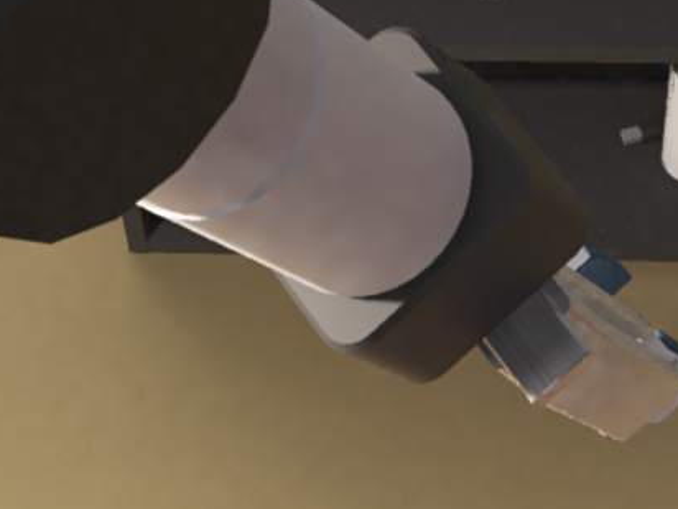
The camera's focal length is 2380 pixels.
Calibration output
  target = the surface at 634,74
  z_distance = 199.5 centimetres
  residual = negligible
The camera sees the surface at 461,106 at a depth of 47.6 centimetres.
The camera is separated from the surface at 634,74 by 199.5 centimetres.
